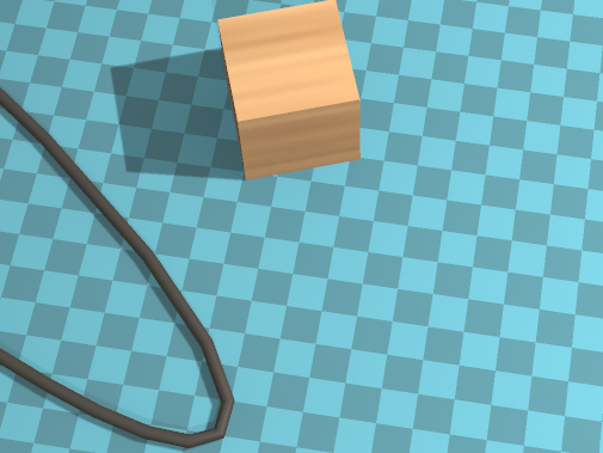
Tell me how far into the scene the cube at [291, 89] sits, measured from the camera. 373 millimetres
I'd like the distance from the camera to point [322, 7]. 382 millimetres
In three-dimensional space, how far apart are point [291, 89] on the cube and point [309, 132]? 12 millimetres
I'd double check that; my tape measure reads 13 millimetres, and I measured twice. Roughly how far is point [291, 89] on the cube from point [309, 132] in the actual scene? 13 millimetres
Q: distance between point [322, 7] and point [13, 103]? 85 millimetres
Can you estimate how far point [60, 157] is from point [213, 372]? 71 millimetres
